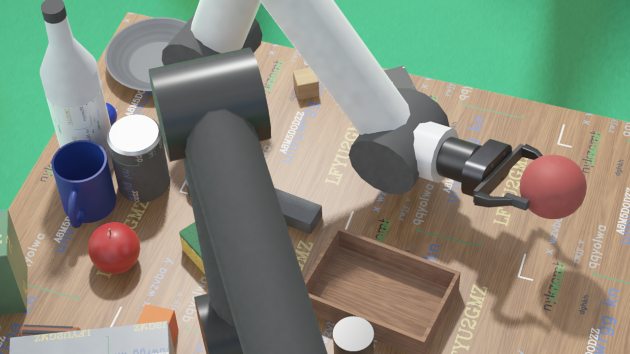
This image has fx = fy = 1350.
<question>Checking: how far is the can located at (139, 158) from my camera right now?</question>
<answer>1.8 m</answer>
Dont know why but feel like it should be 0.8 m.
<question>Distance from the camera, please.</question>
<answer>1.8 m</answer>
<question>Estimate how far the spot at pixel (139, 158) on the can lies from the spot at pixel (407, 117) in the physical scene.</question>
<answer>0.4 m</answer>
